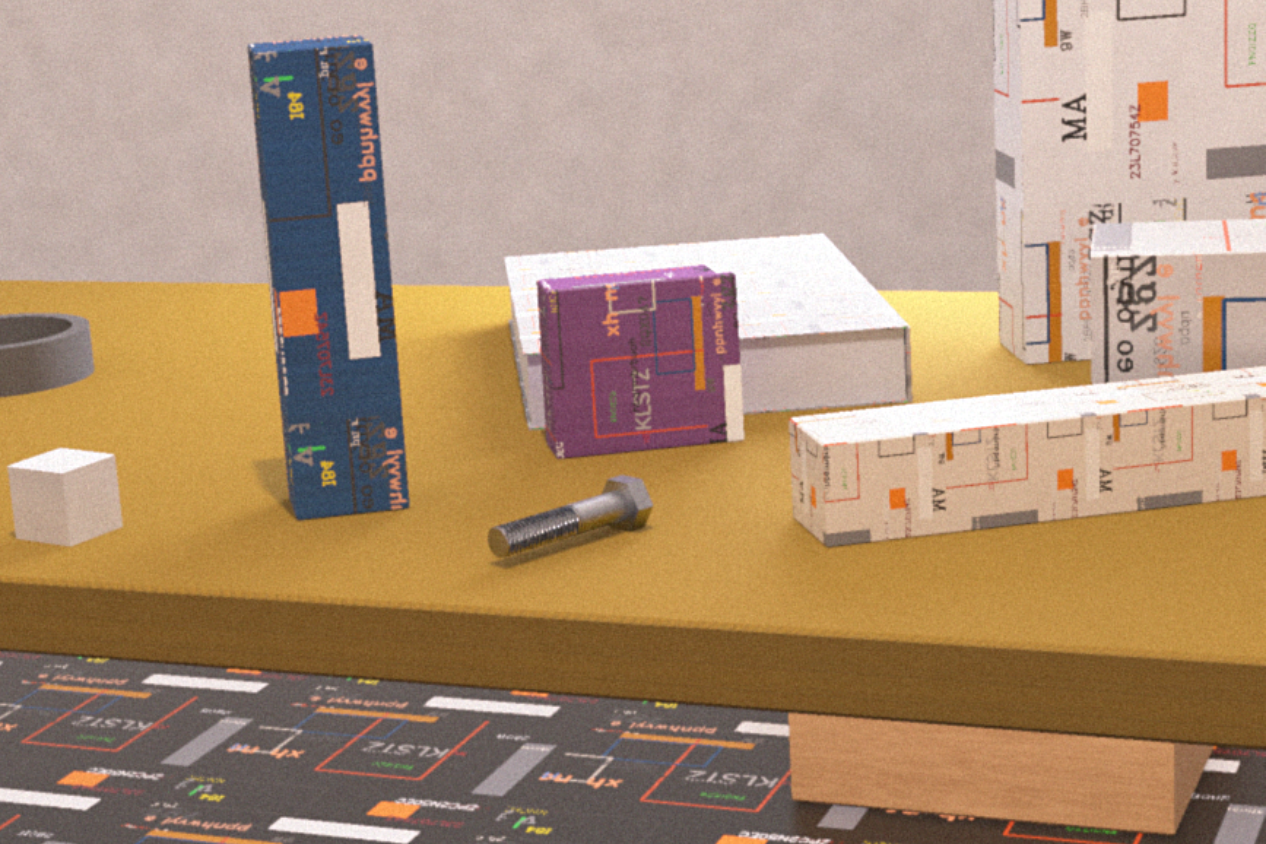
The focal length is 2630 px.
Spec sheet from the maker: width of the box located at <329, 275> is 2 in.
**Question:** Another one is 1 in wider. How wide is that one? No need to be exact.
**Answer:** 3 in

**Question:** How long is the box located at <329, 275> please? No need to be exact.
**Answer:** 8 in

